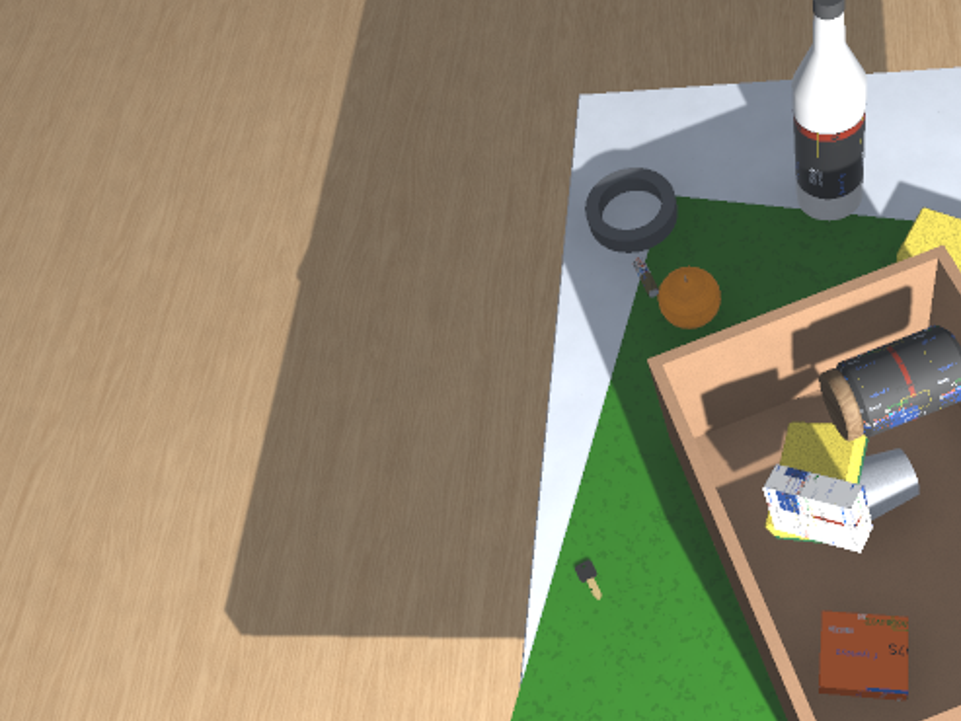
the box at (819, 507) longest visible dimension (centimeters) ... 9.4
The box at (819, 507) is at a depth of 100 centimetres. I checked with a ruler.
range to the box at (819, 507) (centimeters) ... 100
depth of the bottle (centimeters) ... 119.1
